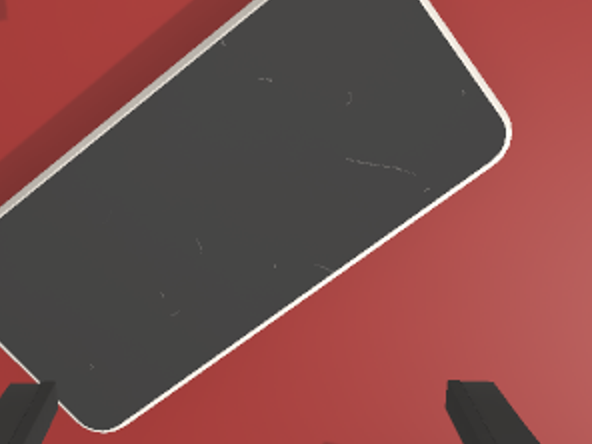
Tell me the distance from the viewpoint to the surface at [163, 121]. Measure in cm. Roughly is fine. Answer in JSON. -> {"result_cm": 14}
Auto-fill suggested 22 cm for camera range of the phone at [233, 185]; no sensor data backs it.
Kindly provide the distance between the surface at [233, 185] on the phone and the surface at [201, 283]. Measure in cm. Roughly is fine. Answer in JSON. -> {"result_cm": 3}
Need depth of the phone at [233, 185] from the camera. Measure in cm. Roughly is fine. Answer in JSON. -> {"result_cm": 15}
